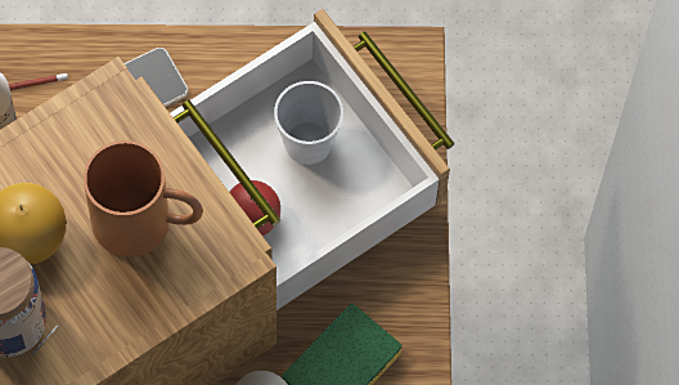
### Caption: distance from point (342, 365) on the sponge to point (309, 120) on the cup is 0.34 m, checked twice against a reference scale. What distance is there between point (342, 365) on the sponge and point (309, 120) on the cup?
0.34 m

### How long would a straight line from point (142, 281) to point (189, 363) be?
0.16 m

